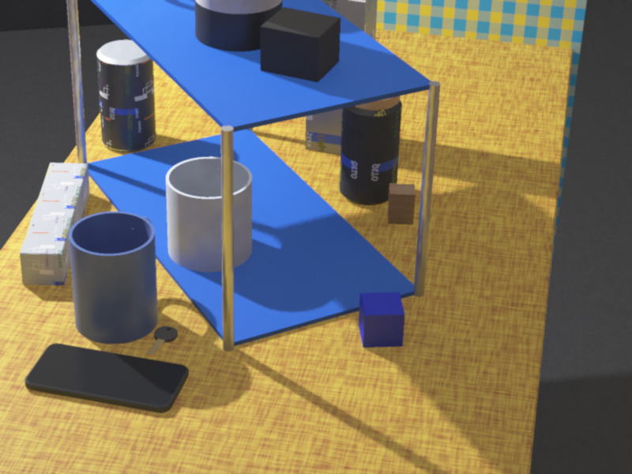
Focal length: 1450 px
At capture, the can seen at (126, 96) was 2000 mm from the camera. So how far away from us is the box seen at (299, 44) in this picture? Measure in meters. 1.59
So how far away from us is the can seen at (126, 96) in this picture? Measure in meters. 2
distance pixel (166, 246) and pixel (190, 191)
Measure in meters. 0.08
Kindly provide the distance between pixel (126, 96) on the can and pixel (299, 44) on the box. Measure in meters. 0.47
